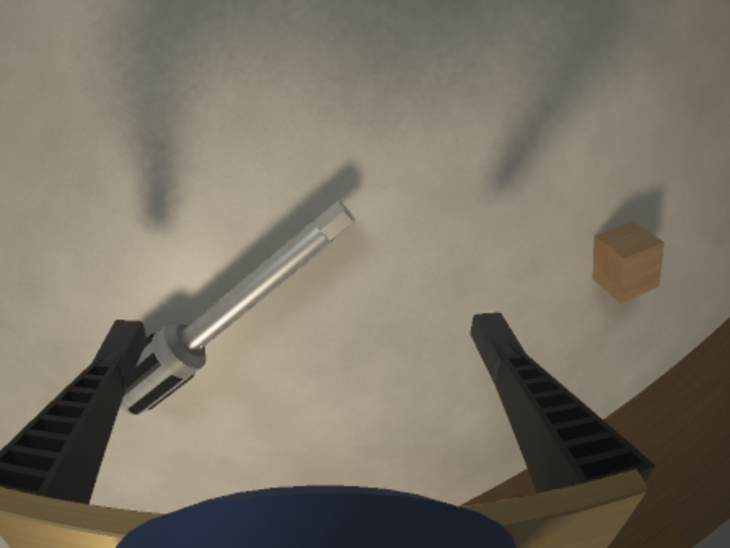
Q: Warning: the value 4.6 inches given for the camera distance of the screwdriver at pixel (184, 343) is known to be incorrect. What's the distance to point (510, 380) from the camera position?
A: About 4.6 inches
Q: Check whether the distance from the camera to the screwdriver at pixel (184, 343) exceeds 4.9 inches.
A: Yes
